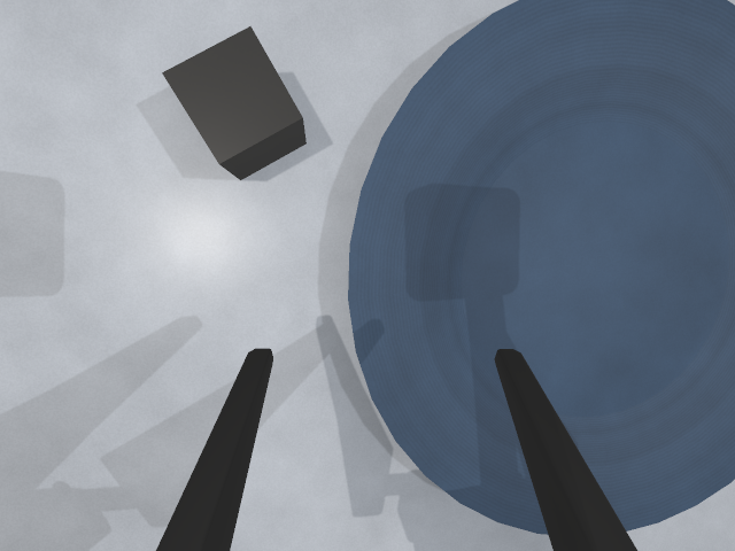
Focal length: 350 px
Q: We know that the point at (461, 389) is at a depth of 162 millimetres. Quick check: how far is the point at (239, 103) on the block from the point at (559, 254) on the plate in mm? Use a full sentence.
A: The distance from the point at (239, 103) on the block to the point at (559, 254) on the plate is 154 millimetres.
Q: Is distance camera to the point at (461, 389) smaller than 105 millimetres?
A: Nope
